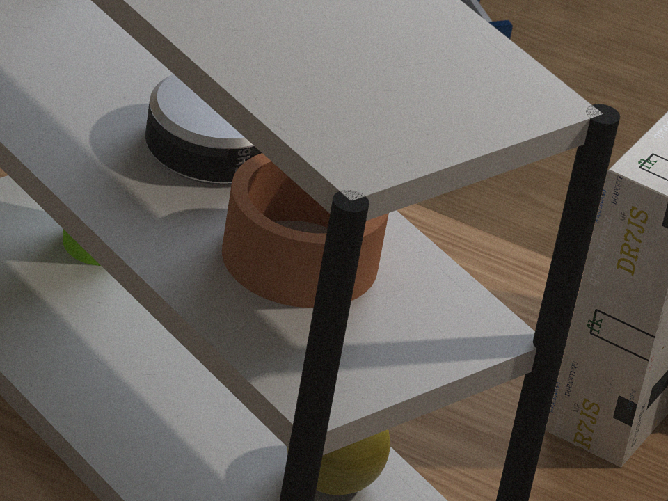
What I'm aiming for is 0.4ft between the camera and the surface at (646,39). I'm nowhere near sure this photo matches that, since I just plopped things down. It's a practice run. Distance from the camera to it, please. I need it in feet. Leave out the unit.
13.9
